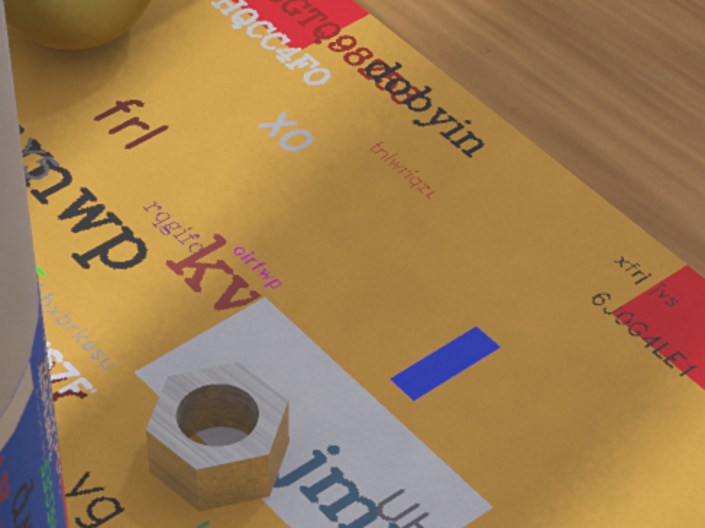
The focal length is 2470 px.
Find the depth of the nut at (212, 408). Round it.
51 cm
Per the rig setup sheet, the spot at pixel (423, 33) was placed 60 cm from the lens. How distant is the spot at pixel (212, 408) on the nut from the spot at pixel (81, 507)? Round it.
3 cm
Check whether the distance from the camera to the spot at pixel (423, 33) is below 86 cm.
yes
